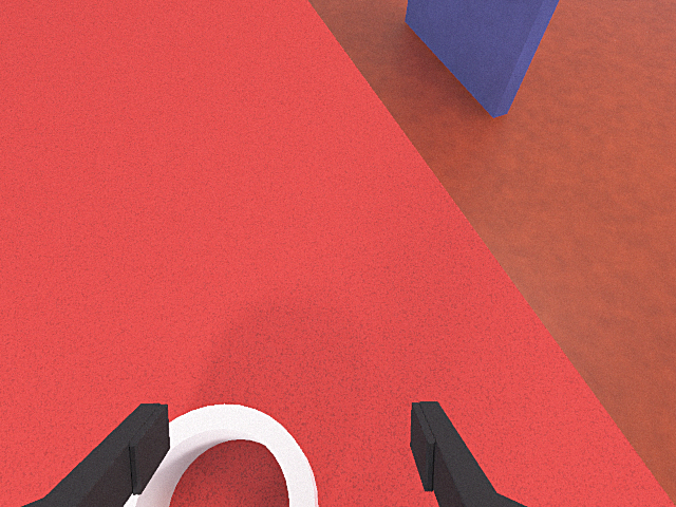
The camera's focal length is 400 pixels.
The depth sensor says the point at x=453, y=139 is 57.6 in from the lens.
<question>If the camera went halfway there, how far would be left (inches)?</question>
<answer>28.8 in</answer>
